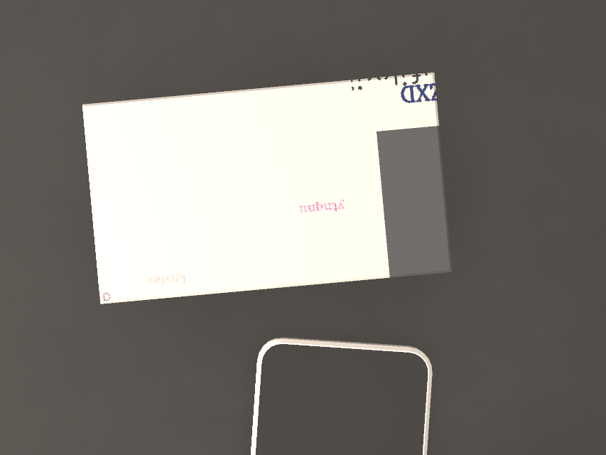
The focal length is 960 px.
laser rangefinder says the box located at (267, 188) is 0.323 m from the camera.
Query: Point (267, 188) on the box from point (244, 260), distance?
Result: Straight line: 0.026 m.
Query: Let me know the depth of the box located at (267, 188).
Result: It's 0.323 m away.
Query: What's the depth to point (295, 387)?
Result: 0.394 m from the camera.
